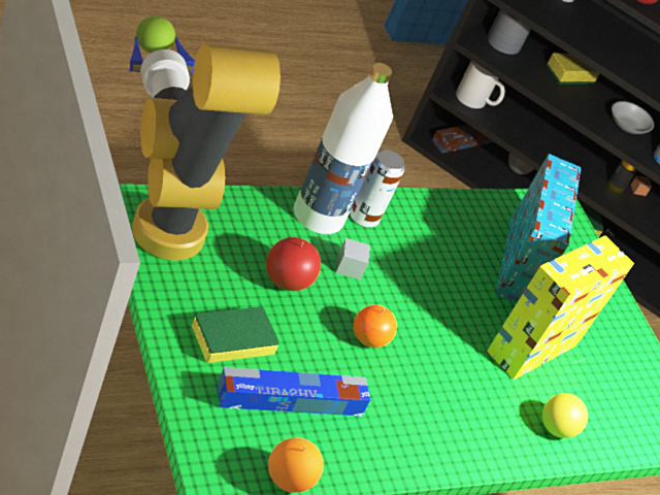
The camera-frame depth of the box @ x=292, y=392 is 1.78 meters.
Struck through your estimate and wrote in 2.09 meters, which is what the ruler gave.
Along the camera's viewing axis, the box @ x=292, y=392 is 2.09 meters out.
